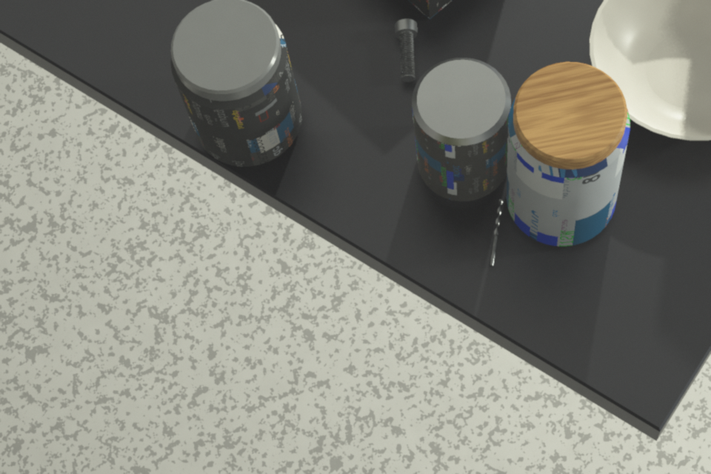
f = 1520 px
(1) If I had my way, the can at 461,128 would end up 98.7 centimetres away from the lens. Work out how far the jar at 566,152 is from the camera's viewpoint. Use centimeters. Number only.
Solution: 105.8
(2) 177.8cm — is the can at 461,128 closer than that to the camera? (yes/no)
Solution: yes
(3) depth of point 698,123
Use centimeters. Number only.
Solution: 121.8
